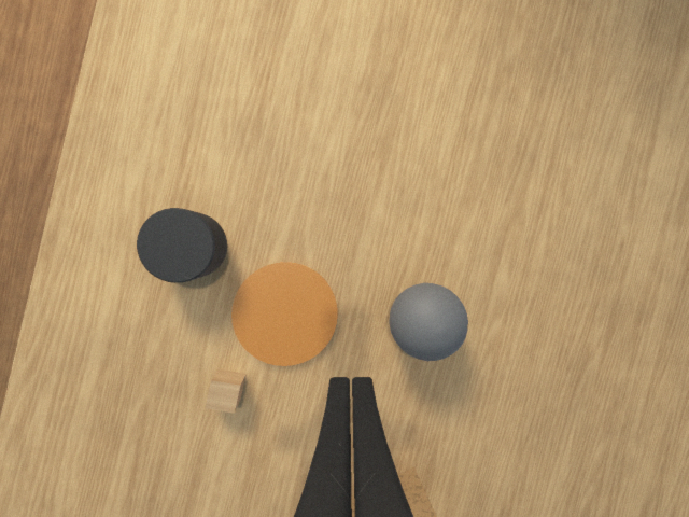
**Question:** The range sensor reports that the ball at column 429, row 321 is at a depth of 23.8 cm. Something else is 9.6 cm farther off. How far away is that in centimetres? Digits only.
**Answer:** 33.4

